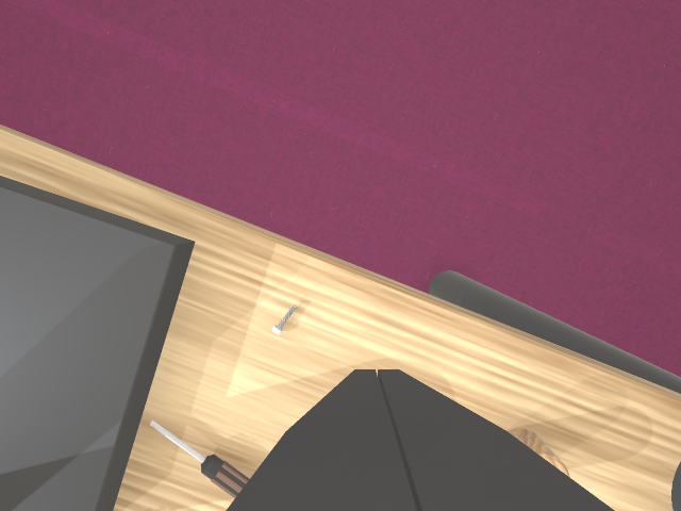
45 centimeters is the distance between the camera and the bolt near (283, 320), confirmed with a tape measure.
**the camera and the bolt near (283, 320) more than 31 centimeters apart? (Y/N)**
Y

